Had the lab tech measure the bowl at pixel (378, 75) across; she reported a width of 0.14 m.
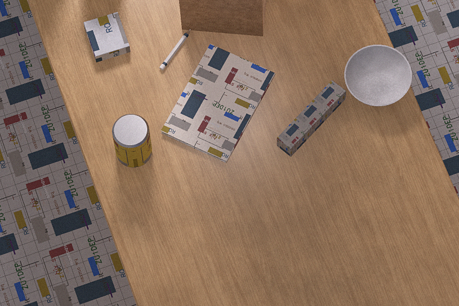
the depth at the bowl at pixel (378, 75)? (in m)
4.75 m
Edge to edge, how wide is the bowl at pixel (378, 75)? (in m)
0.14 m
